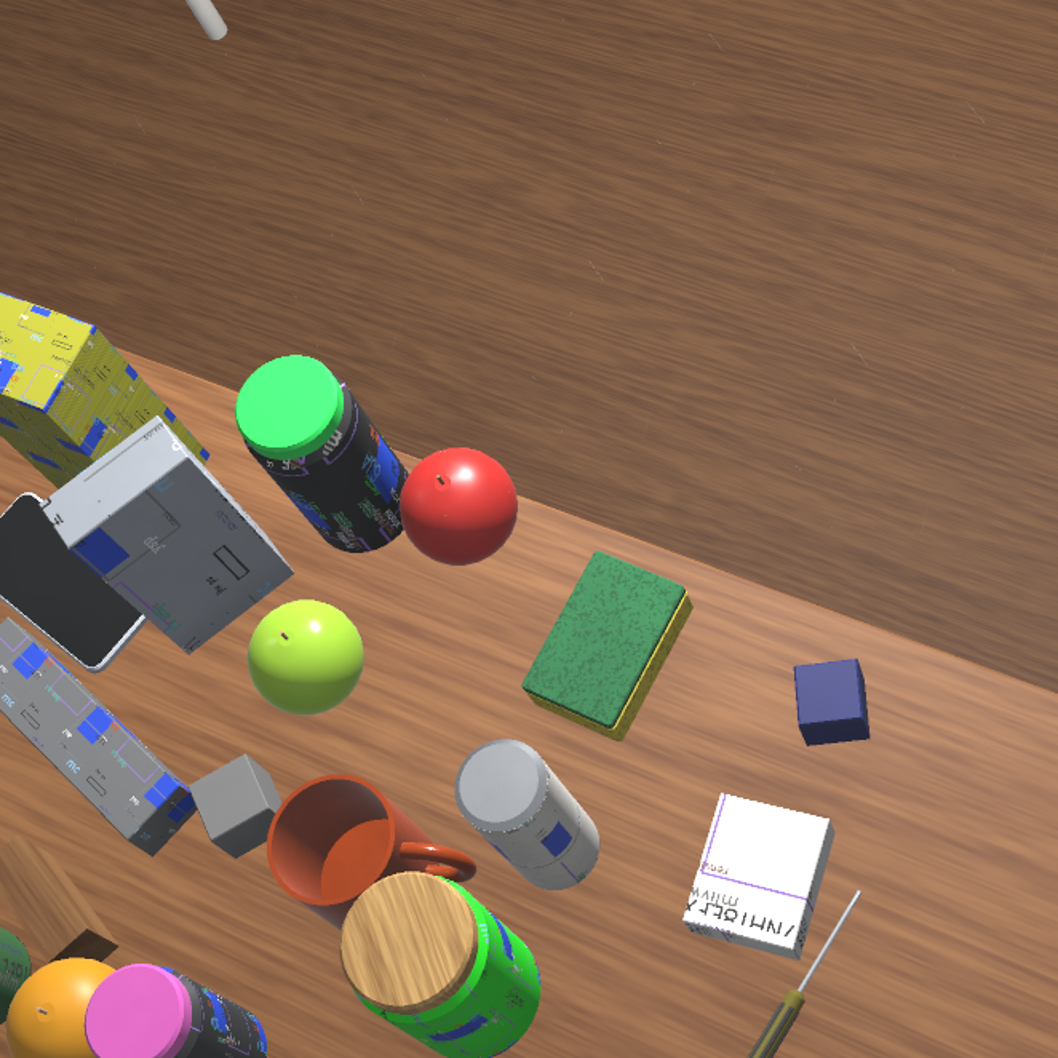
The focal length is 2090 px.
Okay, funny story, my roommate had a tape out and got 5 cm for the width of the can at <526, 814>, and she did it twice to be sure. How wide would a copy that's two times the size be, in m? 0.1 m.
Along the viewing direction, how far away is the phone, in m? About 1.386 m.
